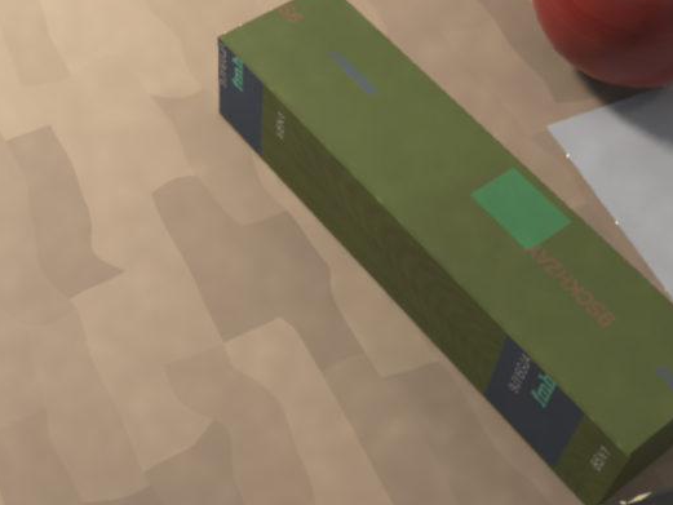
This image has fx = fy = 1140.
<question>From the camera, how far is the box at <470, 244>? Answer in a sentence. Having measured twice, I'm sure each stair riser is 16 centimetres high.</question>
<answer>The camera is 31.9 centimetres from the box at <470, 244>.</answer>
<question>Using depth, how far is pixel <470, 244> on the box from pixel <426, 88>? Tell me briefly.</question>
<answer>About 5.9 centimetres.</answer>
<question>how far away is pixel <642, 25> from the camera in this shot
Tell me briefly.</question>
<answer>Somewhere near 36.2 centimetres.</answer>
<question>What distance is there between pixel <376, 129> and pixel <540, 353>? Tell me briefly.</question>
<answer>About 8.5 centimetres.</answer>
